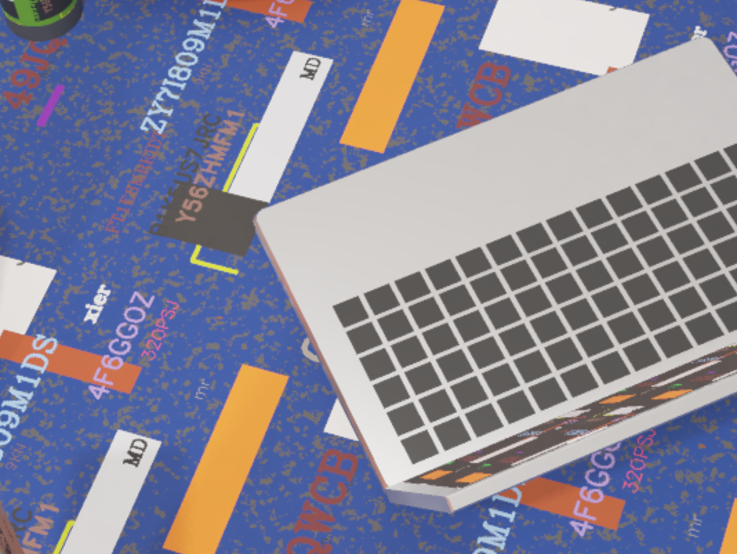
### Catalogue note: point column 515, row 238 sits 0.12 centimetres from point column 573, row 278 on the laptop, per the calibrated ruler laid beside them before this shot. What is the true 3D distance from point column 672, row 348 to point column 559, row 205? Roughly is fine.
11 centimetres

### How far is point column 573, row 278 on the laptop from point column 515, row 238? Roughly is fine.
That 0.12 centimetres doesn't fit this picture. I'd estimate 4 centimetres.

